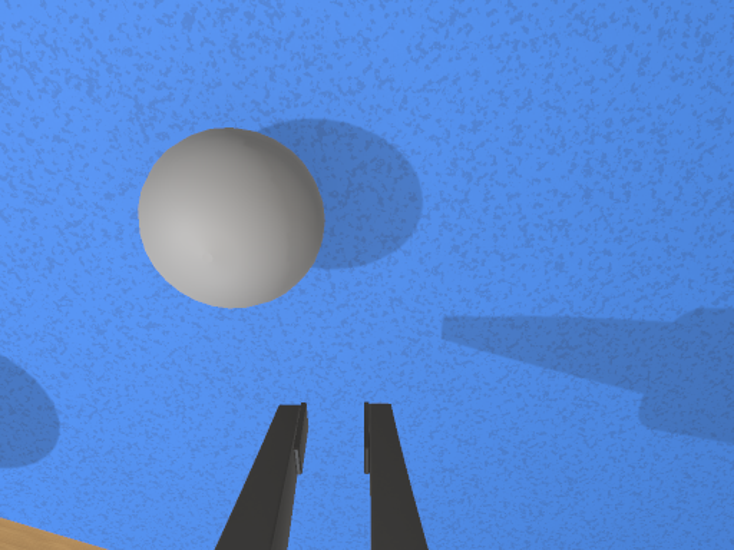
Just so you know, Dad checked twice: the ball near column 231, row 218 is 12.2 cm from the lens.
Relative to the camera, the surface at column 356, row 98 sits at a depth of 15.8 cm.
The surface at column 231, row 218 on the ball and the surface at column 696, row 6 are 15.5 cm apart.
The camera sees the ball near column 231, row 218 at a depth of 12.2 cm.
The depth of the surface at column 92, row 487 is 25.4 cm.
